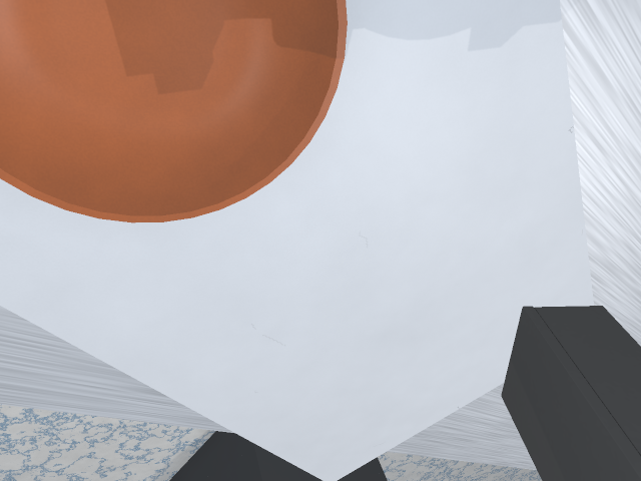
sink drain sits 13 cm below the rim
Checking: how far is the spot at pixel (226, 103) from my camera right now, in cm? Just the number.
17.8
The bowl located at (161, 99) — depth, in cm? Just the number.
17
